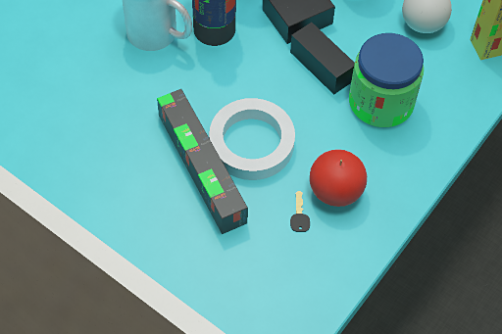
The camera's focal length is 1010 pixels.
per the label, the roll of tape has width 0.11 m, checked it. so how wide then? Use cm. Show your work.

Physical span = 11.0 cm (as stated)
No estimate is needed, so the answer is 11.0 cm.
